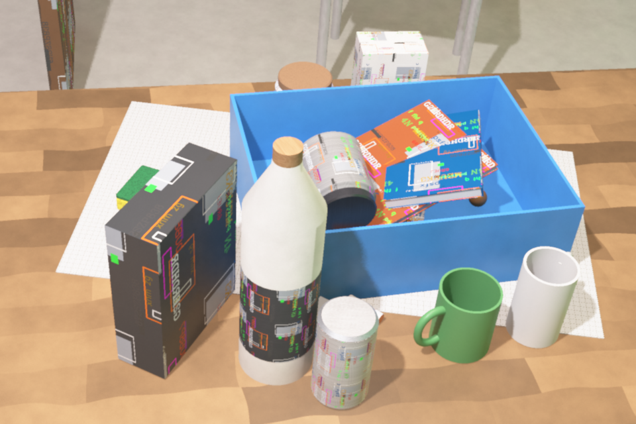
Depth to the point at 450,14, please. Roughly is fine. 312 cm
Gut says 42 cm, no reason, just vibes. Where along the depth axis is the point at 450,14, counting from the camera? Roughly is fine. 312 cm
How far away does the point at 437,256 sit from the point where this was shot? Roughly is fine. 119 cm
